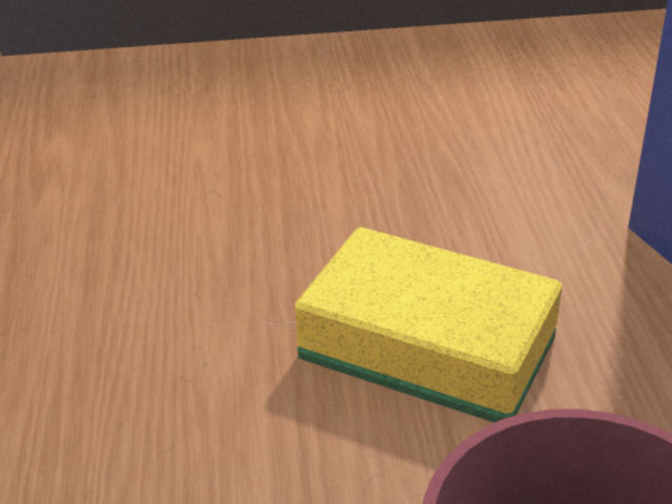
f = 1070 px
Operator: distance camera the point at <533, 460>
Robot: Maybe 28 centimeters.
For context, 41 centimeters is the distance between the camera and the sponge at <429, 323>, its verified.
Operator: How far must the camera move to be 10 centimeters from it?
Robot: That comes to 31 centimeters.
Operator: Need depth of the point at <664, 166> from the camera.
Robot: The depth is 47 centimeters.
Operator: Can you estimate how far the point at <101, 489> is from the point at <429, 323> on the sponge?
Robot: I get 14 centimeters.
